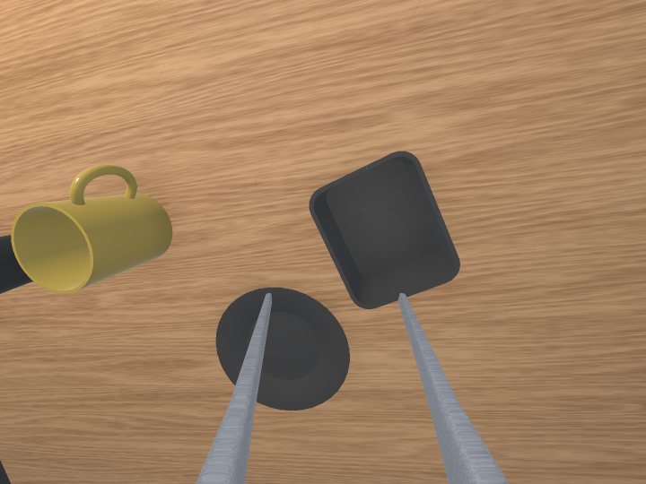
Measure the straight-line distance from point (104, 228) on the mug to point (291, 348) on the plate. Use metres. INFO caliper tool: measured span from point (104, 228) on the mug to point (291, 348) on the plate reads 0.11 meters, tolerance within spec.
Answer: 0.11
